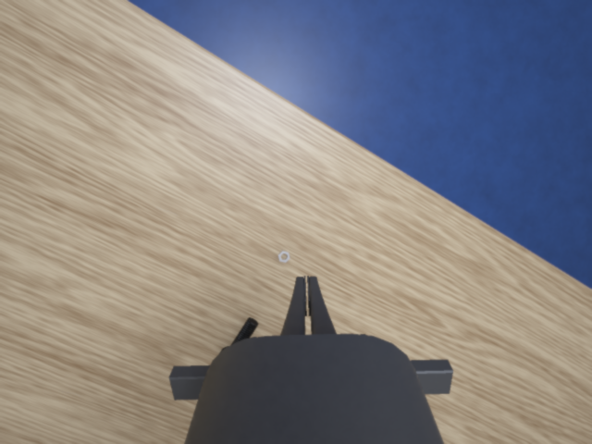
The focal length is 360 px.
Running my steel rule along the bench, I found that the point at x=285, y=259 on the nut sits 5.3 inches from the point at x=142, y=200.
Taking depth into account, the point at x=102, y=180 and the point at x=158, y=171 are 1.8 inches apart.
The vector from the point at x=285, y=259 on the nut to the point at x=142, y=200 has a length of 5.3 inches.
